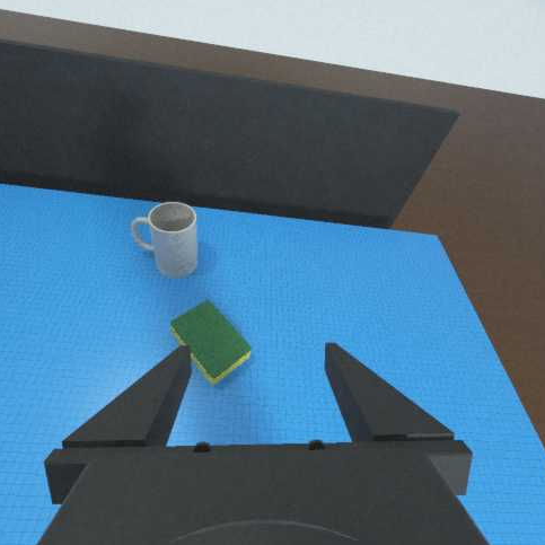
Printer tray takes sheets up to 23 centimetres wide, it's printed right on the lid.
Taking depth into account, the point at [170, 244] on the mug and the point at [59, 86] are 50 centimetres apart.
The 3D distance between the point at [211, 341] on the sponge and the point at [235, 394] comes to 8 centimetres.
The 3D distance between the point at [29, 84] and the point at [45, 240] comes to 38 centimetres.
